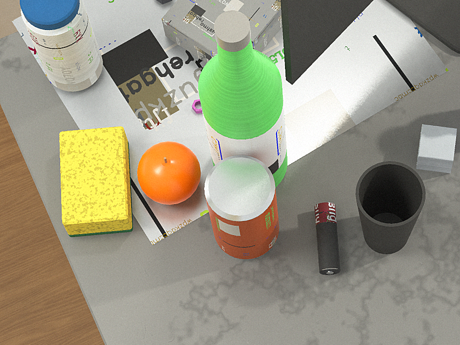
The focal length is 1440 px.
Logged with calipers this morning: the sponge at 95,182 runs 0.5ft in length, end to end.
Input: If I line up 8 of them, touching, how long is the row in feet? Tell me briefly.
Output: That comes to 4ft.
